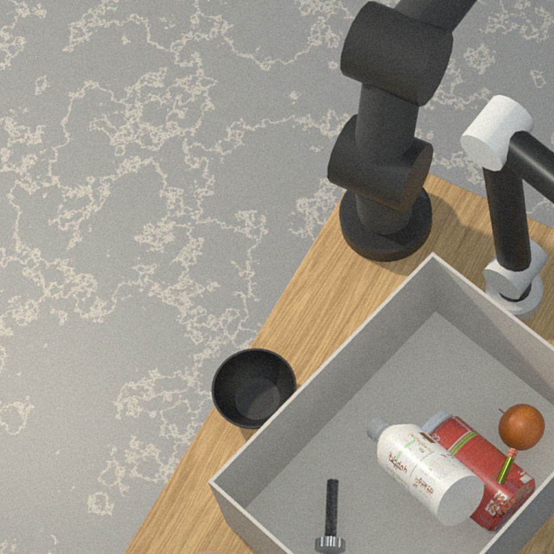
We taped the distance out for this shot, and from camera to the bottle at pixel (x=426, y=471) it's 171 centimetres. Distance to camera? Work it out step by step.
Distance: about 171.0 cm, as given
So the depth is 171.0 cm.
